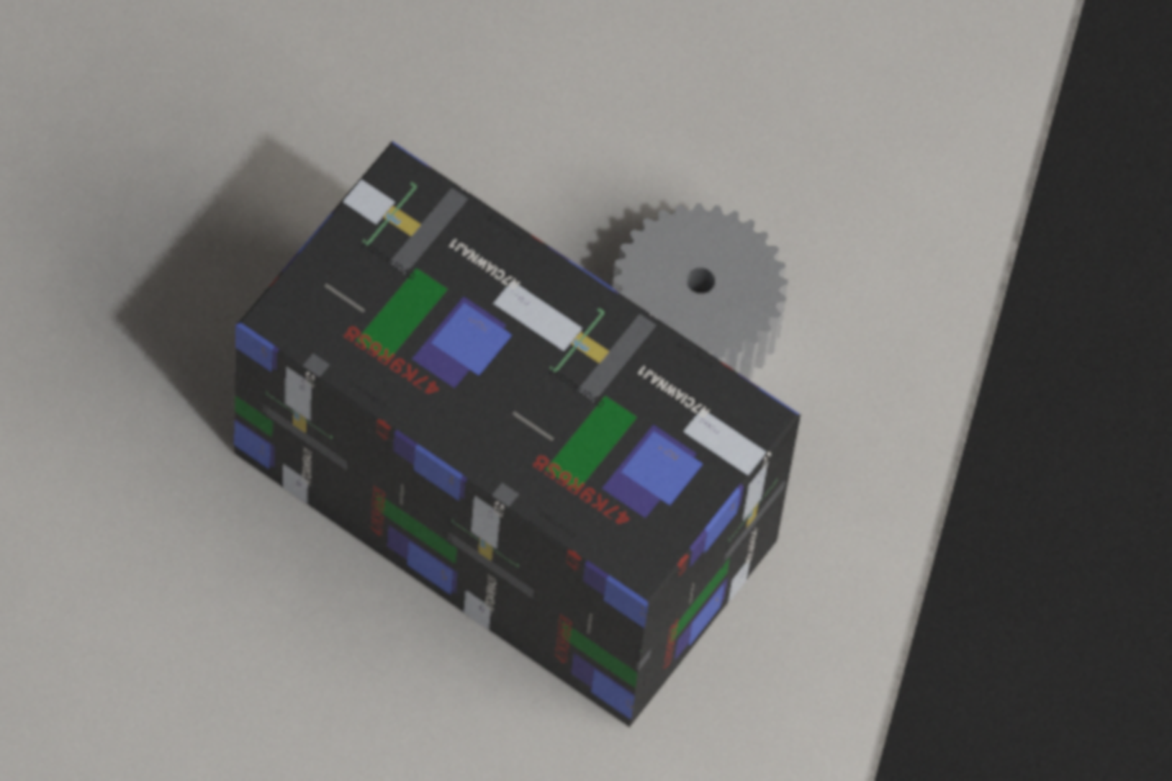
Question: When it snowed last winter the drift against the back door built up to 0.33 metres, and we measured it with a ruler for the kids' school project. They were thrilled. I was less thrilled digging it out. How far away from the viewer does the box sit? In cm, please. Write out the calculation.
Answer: Actual size ≈ 13.8 cm
Opposite edges: (281, 271), (739, 588)
Apparent size = √((739 − 281)² + (588 − 271)²) = 557 px
Focal length ≈ 6750 px
Distance from the camera = focal length × actual size / apparent size = 6750 × 13.8 / 557 = 167.2 cm
